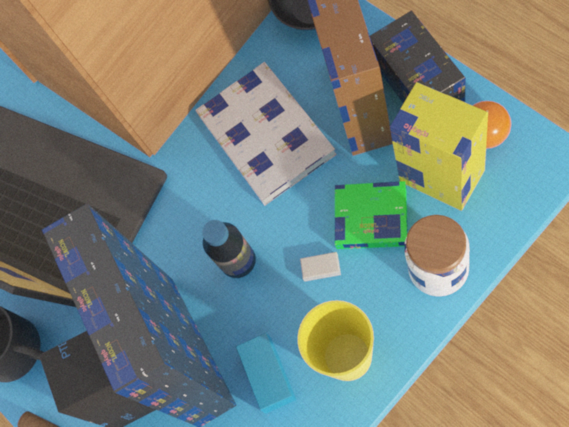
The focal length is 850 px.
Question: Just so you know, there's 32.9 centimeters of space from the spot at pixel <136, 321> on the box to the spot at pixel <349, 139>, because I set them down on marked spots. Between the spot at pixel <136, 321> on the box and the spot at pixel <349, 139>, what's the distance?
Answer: You said it's 32.9 centimeters.

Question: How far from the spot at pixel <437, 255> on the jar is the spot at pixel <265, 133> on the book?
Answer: Straight line: 25.6 centimeters.

